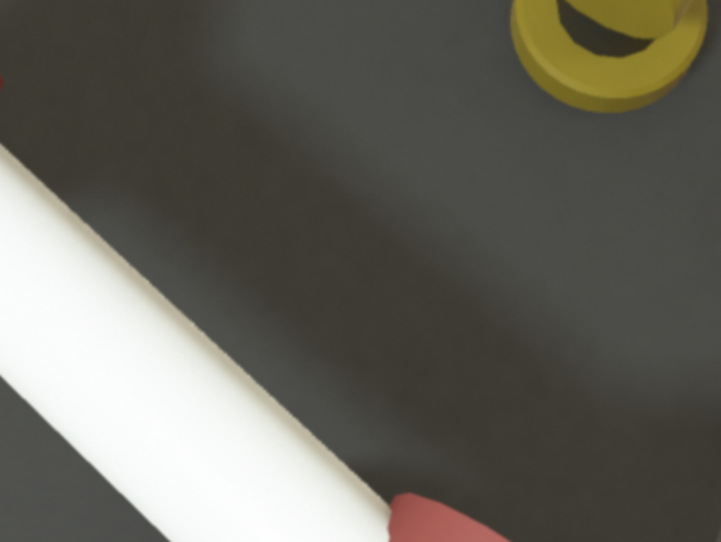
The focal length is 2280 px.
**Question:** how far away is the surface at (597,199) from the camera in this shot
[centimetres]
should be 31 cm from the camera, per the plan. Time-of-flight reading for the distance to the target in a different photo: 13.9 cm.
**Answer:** 146.3 cm

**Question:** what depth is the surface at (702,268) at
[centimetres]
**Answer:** 145.4 cm

